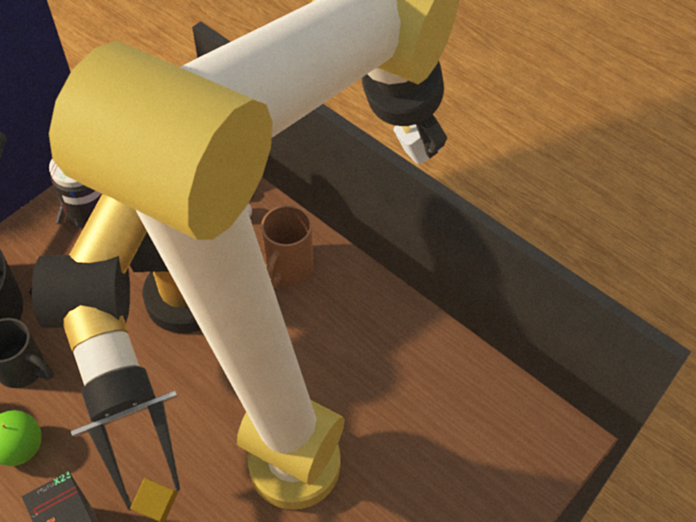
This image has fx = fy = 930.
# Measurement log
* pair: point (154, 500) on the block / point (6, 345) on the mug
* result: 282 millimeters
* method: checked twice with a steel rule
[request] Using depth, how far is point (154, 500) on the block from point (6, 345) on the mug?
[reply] 282 millimeters
